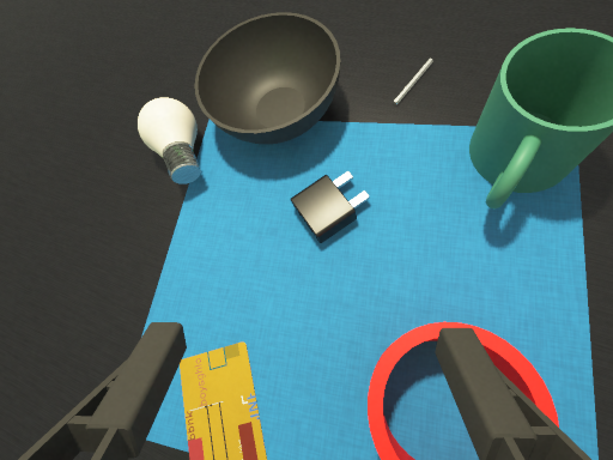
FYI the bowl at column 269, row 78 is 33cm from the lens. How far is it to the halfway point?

Going by the figure you gave, it's 16.5cm.

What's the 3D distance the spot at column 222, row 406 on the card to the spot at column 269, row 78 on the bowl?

Straight line: 28.2cm.

